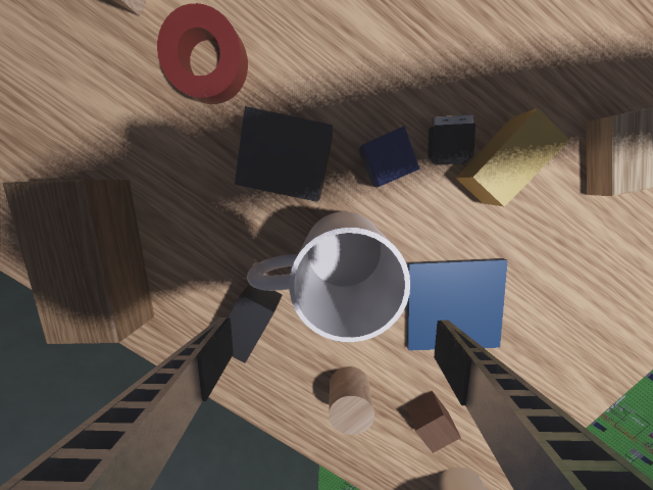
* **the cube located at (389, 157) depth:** 8.1 in
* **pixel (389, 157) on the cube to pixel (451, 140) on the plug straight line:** 2.3 in
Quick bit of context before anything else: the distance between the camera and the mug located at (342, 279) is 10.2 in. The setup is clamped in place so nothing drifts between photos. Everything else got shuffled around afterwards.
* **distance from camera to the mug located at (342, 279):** 10.2 in
